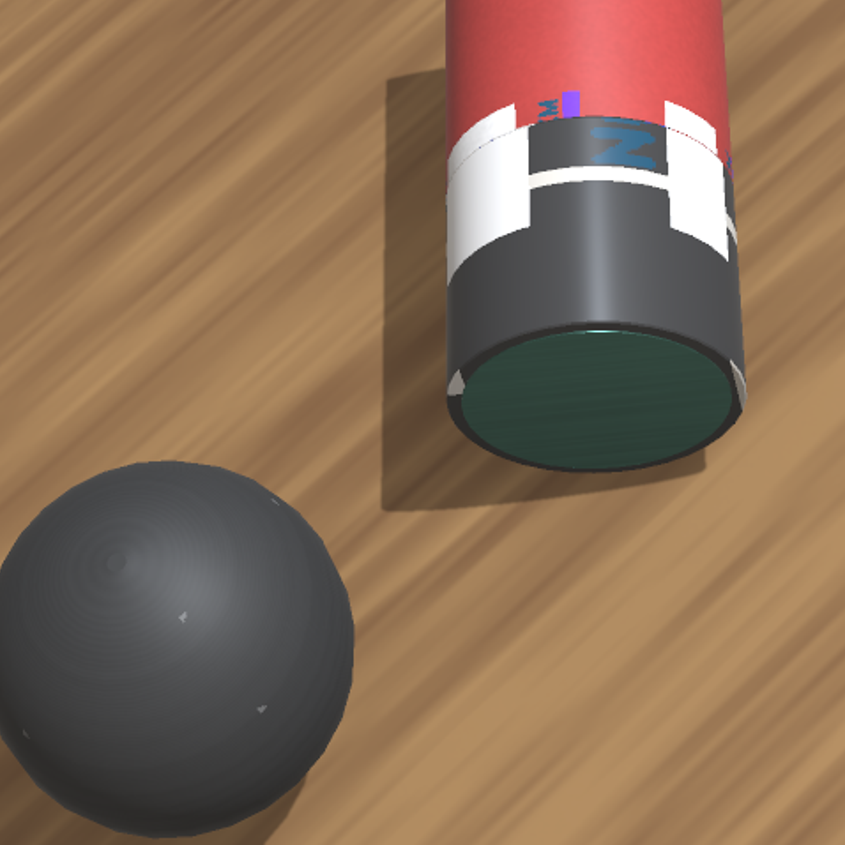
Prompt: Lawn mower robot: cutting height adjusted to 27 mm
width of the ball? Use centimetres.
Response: 3.8cm

